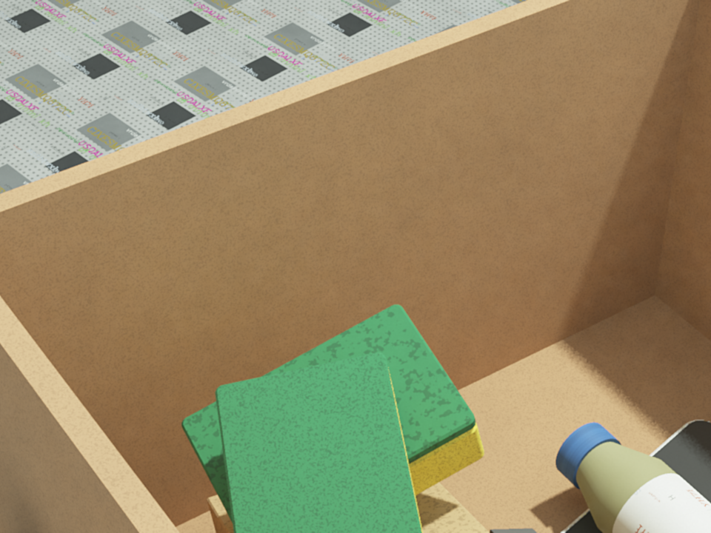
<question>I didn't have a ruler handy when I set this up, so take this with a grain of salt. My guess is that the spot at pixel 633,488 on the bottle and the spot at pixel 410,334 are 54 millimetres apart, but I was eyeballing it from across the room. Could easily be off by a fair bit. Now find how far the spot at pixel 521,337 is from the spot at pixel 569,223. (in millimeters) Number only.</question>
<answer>70</answer>
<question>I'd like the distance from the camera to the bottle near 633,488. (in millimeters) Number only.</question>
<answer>739</answer>
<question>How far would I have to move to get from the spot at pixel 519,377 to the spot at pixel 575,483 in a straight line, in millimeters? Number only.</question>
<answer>100</answer>
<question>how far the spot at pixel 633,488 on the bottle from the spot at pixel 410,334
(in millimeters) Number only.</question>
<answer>146</answer>
